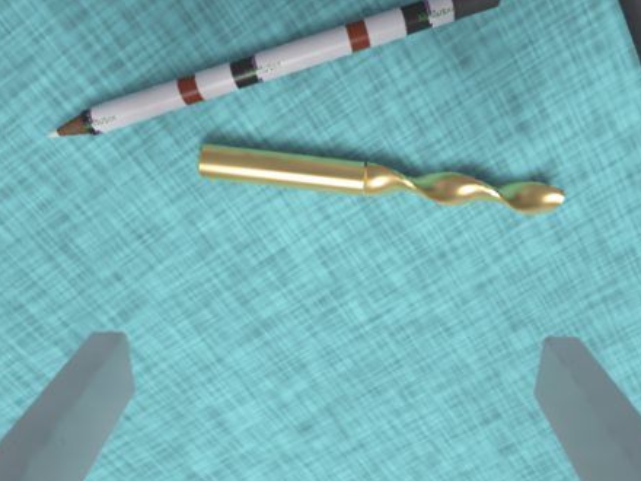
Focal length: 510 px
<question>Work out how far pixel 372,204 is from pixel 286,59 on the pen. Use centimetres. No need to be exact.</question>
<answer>Approx. 5 cm</answer>
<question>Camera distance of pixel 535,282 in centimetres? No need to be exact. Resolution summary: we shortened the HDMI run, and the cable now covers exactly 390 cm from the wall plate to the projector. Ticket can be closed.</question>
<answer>Approx. 18 cm</answer>
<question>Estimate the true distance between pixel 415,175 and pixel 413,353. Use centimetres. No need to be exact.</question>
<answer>Approx. 7 cm</answer>
